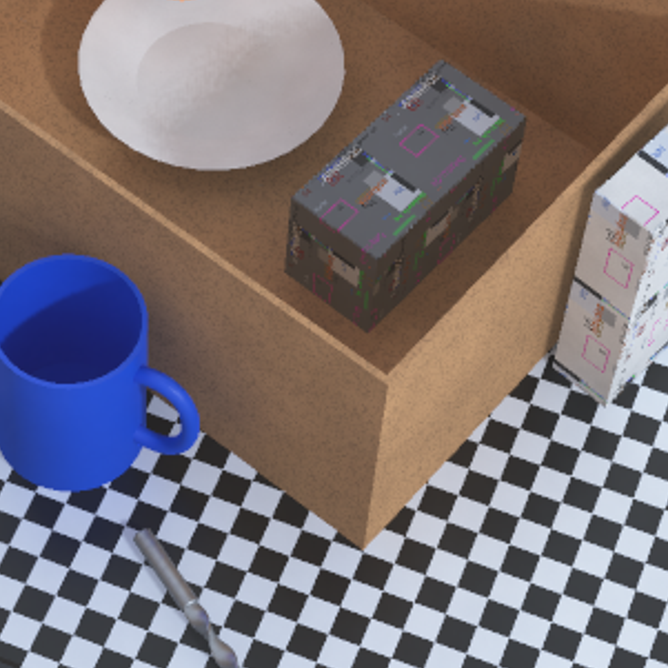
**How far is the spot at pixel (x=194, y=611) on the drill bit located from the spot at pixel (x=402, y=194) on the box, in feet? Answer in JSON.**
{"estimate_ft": 0.8}

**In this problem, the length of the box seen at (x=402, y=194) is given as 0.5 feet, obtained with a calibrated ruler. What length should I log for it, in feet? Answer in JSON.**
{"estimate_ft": 0.5}

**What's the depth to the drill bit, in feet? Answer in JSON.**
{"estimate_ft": 4.9}

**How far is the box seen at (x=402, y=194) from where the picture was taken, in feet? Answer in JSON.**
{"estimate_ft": 5.2}

